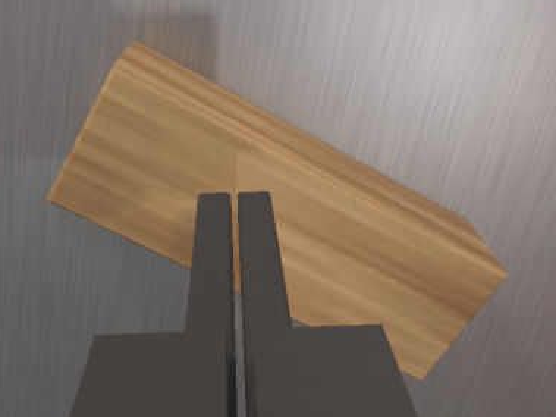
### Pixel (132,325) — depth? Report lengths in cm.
22.2 cm

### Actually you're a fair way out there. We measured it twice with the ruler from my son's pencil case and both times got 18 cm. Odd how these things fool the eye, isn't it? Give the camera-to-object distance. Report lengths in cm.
18 cm

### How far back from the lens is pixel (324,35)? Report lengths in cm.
14.9 cm

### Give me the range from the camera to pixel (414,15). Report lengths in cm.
14.8 cm

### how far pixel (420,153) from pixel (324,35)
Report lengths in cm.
3.8 cm

